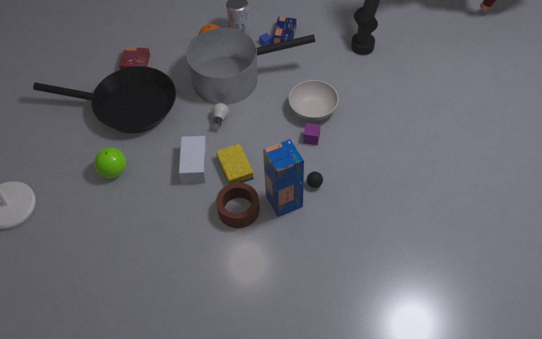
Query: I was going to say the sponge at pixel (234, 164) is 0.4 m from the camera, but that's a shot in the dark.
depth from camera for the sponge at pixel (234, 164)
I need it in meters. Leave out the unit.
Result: 1.7
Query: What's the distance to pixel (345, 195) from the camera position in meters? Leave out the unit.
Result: 1.7
